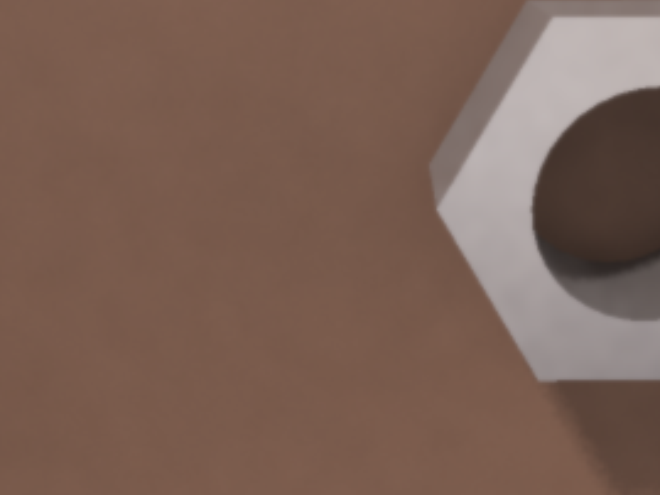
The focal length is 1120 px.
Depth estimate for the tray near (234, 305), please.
The camera depth at the tray near (234, 305) is 140 millimetres.
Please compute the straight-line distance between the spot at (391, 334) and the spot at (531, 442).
A string stretched from the spot at (391, 334) to the spot at (531, 442) would measure 24 millimetres.
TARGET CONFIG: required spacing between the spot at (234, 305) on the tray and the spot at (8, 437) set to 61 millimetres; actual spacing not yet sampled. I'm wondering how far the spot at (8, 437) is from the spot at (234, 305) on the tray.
Taking depth into account, the spot at (234, 305) on the tray and the spot at (8, 437) are 35 millimetres apart.
